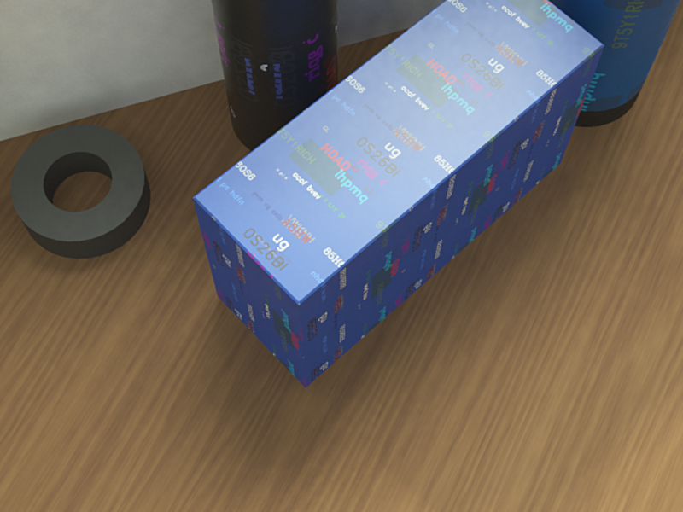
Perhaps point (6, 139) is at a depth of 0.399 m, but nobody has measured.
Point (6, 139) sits 0.544 m from the camera.
